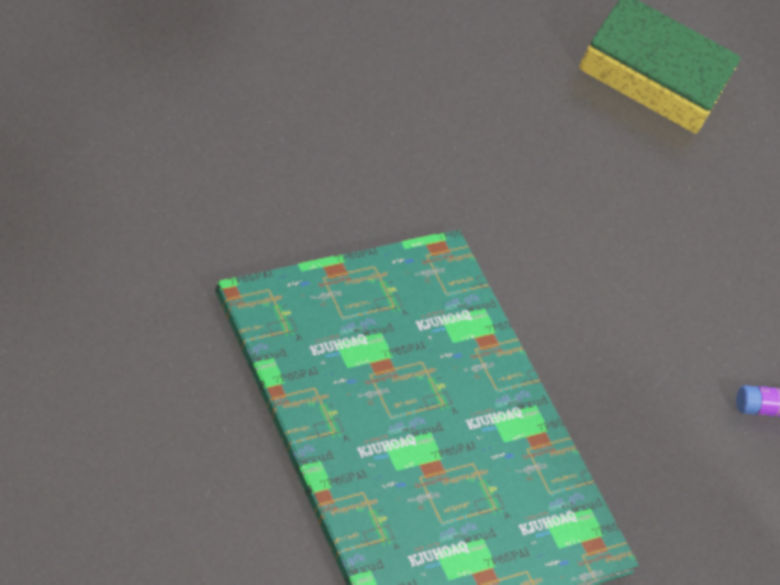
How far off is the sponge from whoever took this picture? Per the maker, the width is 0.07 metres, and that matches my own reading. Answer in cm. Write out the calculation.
Real size = 7.0 cm (from the question)
Edges: (599, 29), (718, 95)
Size in the image = √((718 − 599)² + (95 − 29)²) = 136 px
Focal length ≈ 2120 px
Distance = focal length × real size ÷ size in the image = 2120 × 7.0 ÷ 136 = 109.1 cm
